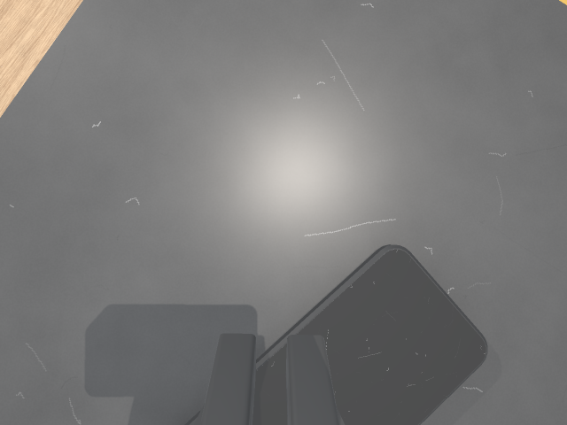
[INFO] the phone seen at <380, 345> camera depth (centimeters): 16.1
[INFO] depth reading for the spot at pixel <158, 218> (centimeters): 16.4
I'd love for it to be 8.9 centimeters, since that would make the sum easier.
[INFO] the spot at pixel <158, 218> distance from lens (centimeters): 16.4
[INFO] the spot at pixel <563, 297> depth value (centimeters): 17.9
